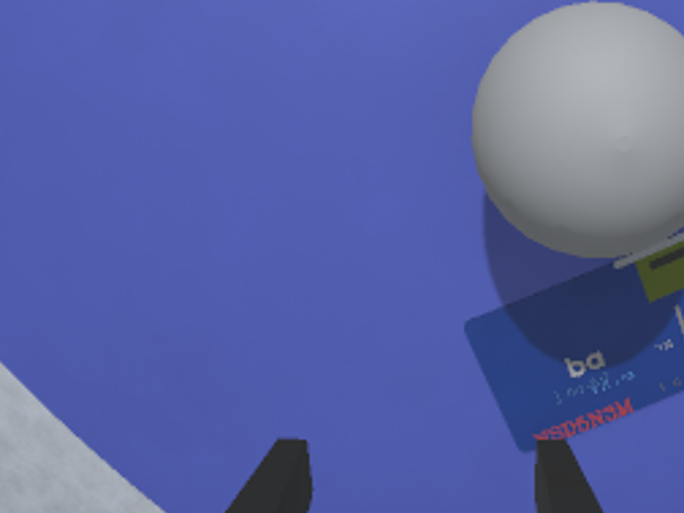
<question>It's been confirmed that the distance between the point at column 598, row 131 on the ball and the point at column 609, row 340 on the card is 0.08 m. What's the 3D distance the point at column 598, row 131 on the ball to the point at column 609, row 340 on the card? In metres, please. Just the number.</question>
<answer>0.08</answer>
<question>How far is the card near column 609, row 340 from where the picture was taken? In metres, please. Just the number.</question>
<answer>0.17</answer>
